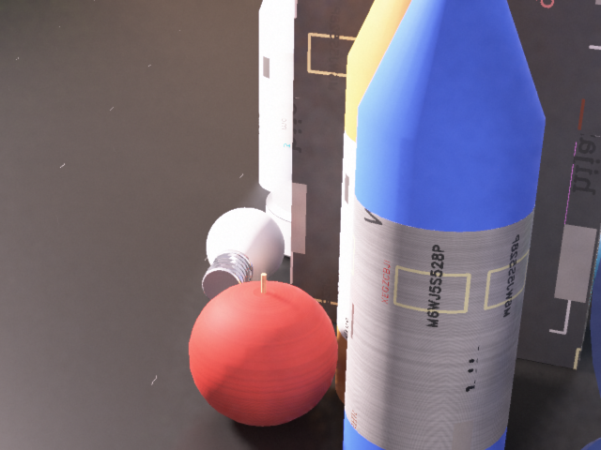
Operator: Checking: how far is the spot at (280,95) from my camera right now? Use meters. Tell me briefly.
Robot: Estimated at 0.773 metres.
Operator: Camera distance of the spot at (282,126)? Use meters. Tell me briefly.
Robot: Depth: 0.783 metres.
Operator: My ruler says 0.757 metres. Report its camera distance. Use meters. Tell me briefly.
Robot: That's 0.757 metres.
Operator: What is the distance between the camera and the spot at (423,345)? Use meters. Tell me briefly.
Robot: 0.407 metres.
